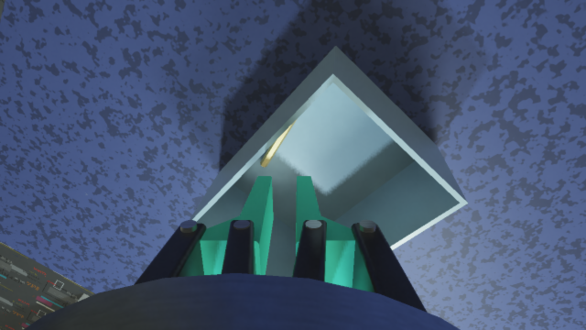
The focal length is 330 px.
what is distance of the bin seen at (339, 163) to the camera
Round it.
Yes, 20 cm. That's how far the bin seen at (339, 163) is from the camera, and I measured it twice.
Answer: 20 cm
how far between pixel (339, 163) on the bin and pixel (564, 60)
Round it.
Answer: 12 cm
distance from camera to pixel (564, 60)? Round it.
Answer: 16 cm
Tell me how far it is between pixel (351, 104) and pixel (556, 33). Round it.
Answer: 10 cm
